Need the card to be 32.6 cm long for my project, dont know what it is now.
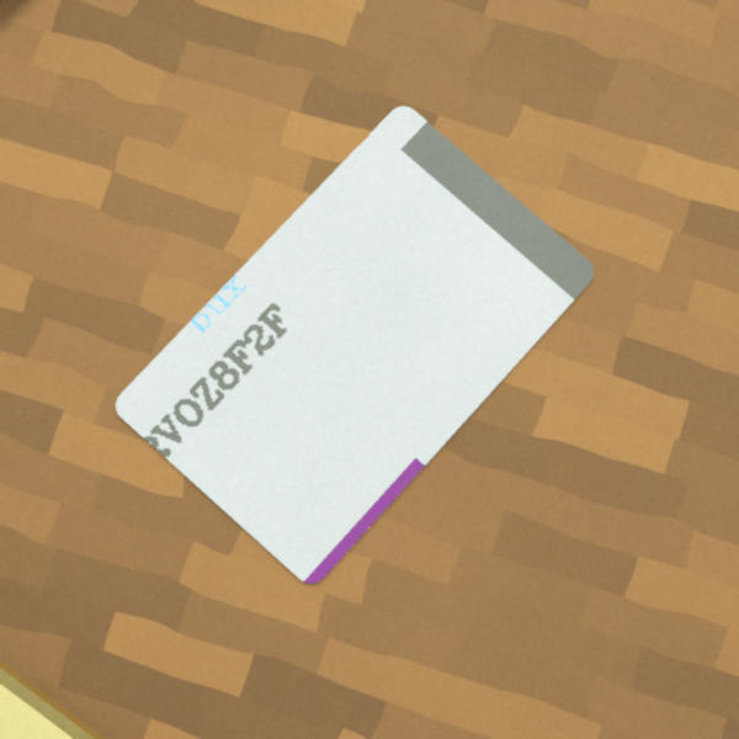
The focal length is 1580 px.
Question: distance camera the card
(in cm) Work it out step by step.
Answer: True size ≈ 8.6 cm
Edge pixels: (210, 498), (497, 181)
Size in the image = √((497 − 210)² + (498 − 181)²) = 428 px
Distance = focal length × true size / size in the image = 1580 × 8.6 / 428 = 31.7 cm
